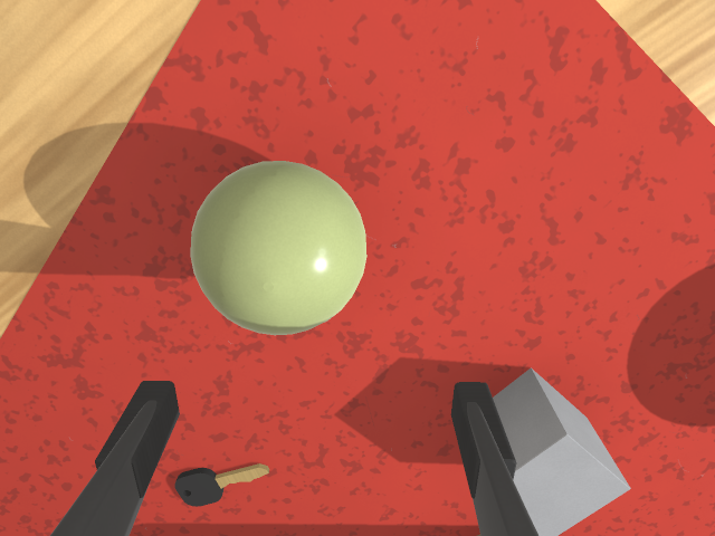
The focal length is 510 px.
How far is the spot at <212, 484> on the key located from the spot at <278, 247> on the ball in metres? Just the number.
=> 0.16
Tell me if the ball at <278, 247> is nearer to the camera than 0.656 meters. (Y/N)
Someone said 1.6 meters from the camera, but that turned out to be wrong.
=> Y
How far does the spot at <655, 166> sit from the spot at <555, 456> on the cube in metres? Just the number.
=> 0.113
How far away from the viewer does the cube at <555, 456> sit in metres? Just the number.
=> 0.191
